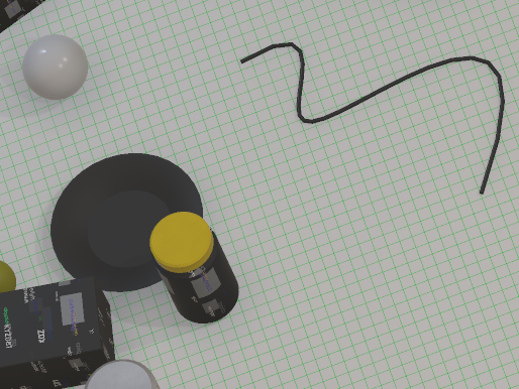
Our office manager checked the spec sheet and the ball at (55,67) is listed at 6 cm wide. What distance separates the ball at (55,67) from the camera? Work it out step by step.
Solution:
Actual span = 6.0 cm (from the question)
Opposite edges: (22, 67), (87, 67)
Span in the image = 87 - 22 = 65 px
Focal length ≈ 5630 px
Depth = focal length · actual span / span in the image = 5630 · 6.0 / 65 = 519.7 cm
